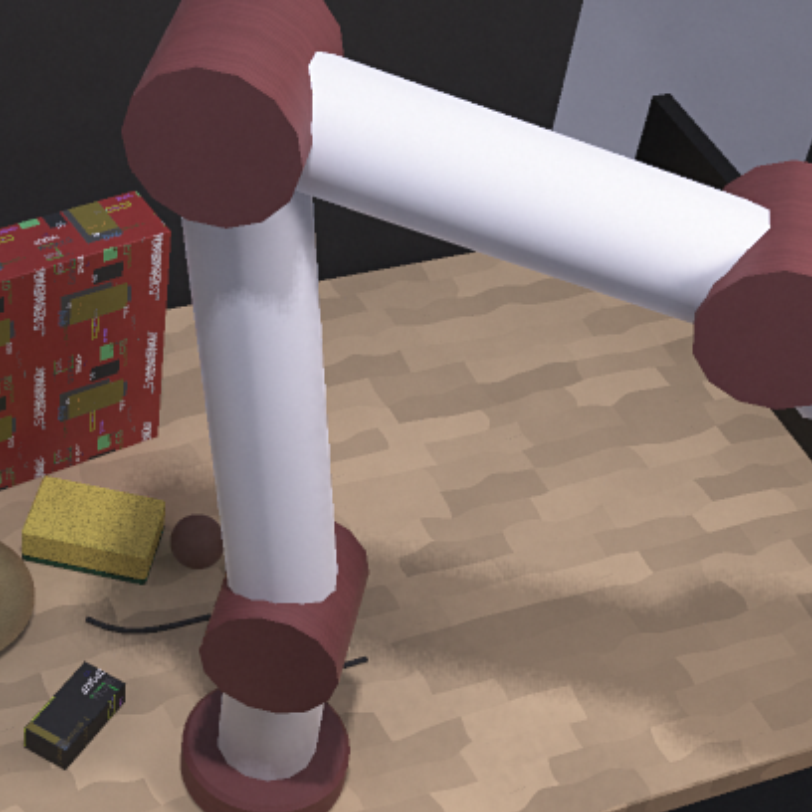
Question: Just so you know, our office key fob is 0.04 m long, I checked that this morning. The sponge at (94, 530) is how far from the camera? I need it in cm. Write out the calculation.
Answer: True span ~ 10.7 cm
Opposite edges: (29, 516), (157, 543)
Span in pixels = sqrt((157 - 29)**2 + (543 - 516)**2) = 131 px
Focal length ~ 1890 px
Depth = focal length * true span / span in pixels = 1890 * 10.7 / 131 = 154.4 cm
